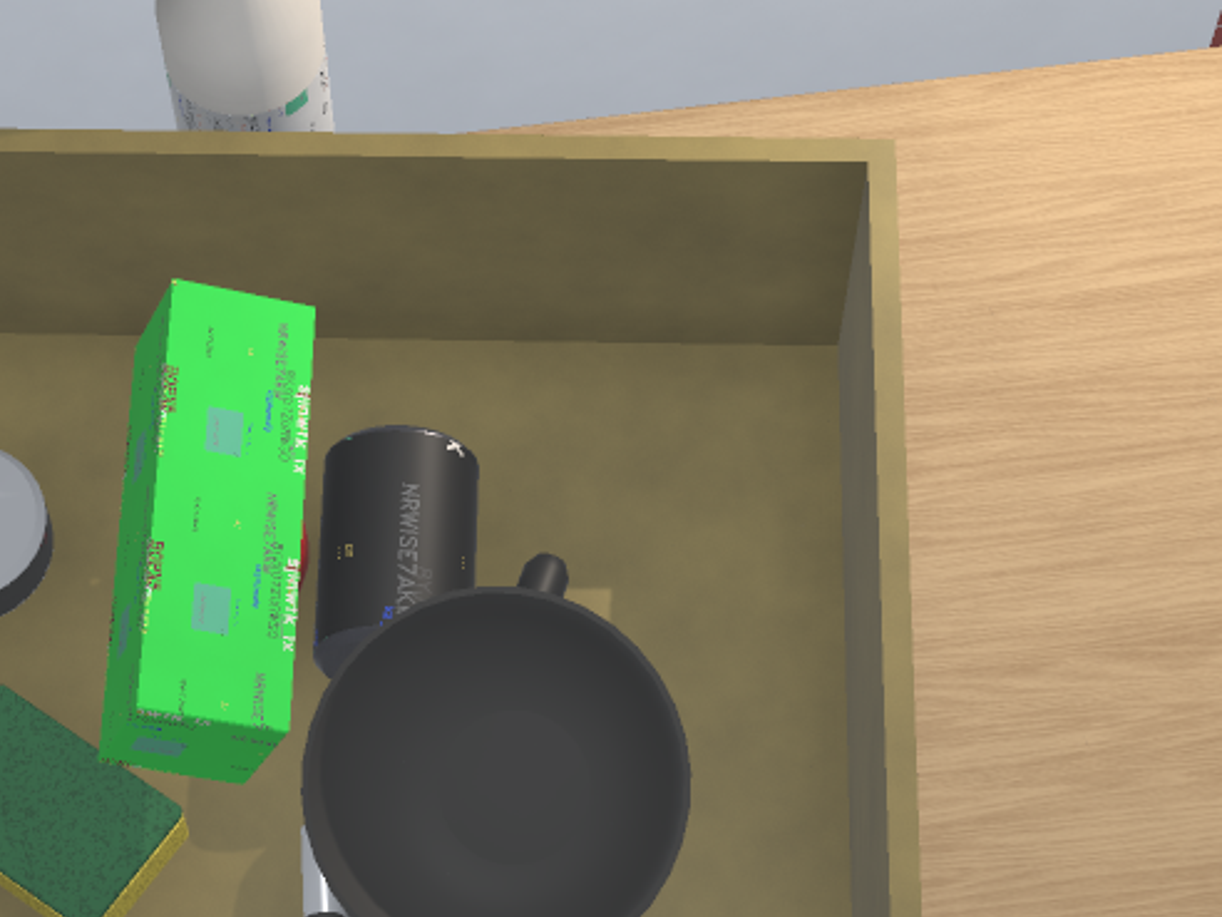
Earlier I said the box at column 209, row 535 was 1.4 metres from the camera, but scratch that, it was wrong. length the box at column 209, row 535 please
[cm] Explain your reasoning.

Distance from the camera ≈ 140.3 cm
Endpoints: (191, 774), (234, 292)
Span in pixels = √((234 - 191)² + (774 - 292)²) = 484 px
Focal length ≈ 3170 px
Actual span = distance from the camera · span in pixels / focal length = 140.3 · 484 / 3170 = 21.4 cm
